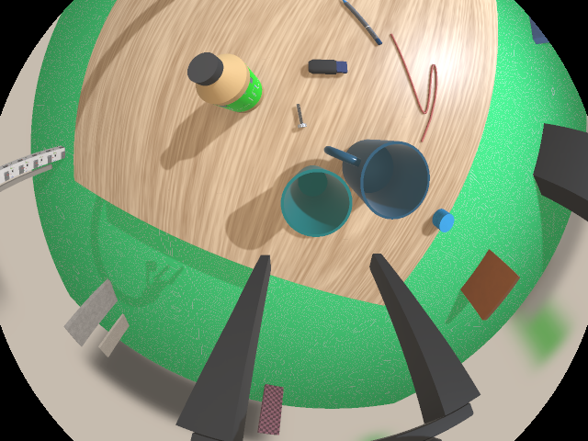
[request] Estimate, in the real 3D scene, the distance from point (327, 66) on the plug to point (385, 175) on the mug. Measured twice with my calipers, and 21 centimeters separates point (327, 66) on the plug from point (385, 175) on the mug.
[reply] 21 centimeters.
